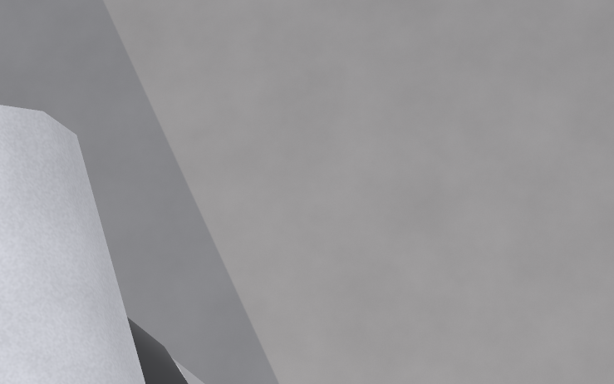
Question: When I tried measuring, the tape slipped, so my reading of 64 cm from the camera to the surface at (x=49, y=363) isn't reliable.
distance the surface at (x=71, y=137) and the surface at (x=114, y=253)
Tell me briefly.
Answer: Measured point to point, the surface at (x=71, y=137) and the surface at (x=114, y=253) are 132.8 cm apart.

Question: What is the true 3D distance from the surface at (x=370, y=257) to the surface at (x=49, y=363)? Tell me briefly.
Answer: As the crow flies, the surface at (x=370, y=257) to the surface at (x=49, y=363) is 134.5 cm.

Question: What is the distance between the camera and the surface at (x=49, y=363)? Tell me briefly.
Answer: The surface at (x=49, y=363) has a depth from the camera of 48.5 cm.

